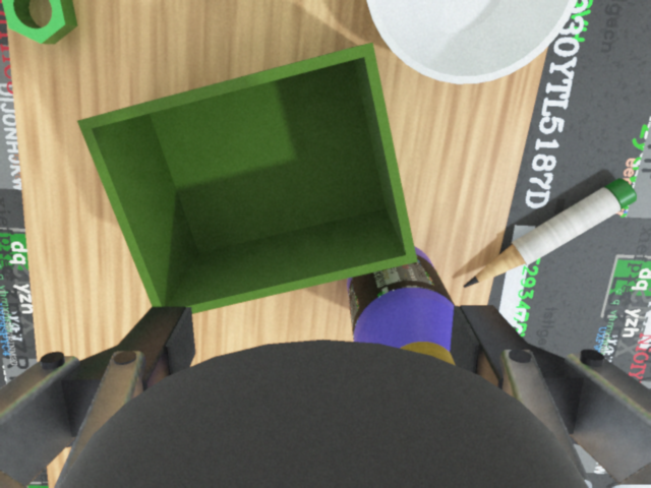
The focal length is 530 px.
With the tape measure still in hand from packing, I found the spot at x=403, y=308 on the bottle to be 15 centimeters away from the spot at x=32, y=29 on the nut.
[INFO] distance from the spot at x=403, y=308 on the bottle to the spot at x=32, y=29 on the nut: 15 centimeters
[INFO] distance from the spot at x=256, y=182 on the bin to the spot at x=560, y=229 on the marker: 12 centimeters
